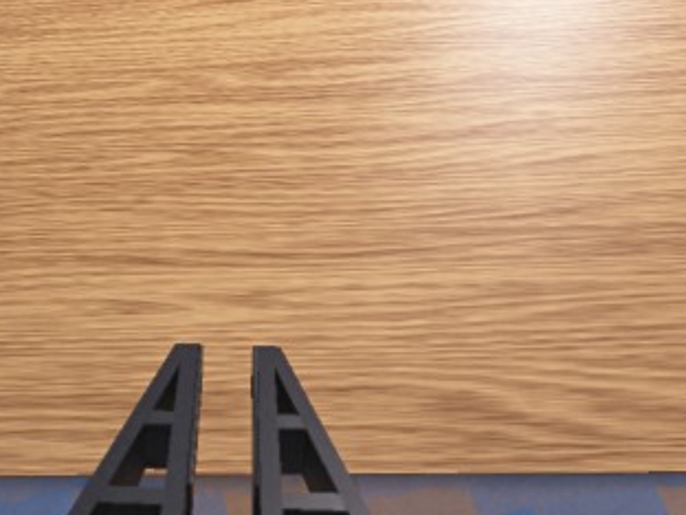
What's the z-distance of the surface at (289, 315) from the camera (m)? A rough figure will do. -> That's 0.25 m.
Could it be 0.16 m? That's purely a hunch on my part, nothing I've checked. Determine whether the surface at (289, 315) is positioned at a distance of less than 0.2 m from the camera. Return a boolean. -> false
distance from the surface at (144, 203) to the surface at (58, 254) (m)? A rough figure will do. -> Estimated: 0.03 m.
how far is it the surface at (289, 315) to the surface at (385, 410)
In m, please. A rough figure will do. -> It's about 0.04 m.
